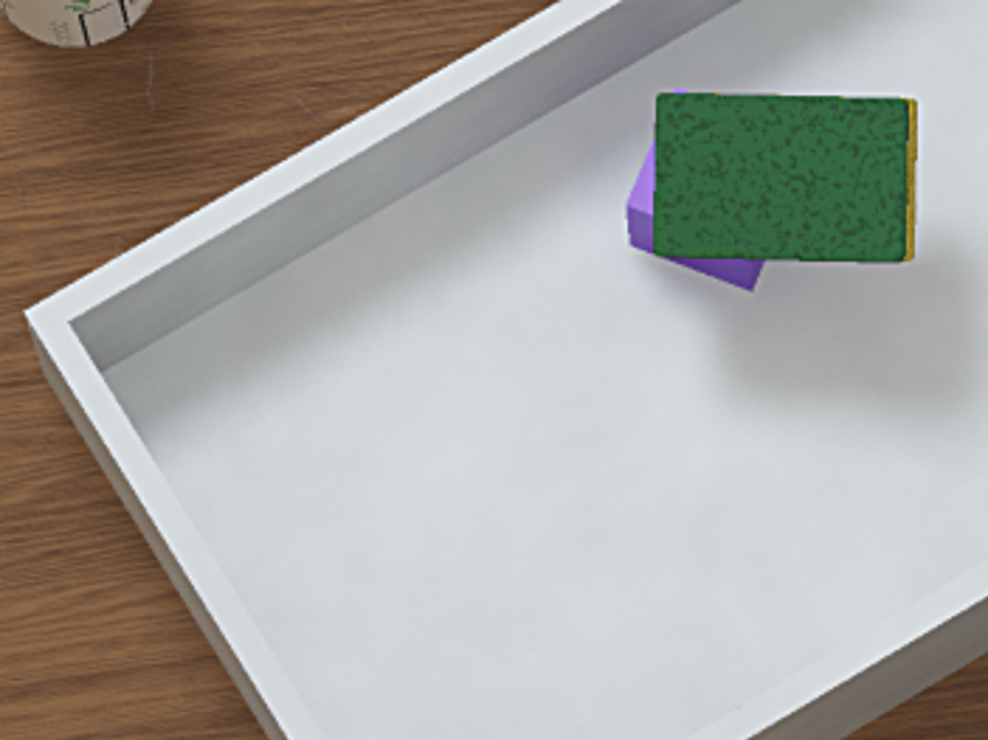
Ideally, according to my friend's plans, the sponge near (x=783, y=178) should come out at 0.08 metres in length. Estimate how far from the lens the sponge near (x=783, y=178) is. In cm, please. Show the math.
Real size ≈ 9.0 cm
Endpoints: (654, 174), (915, 180)
Size in the image = √((915 - 654)² + (180 - 174)²) = 261 px
Focal length ≈ 9030 px
Distance from the camera = focal length · real size / size in the image = 9030 · 9.0 / 261 = 311.4 cm
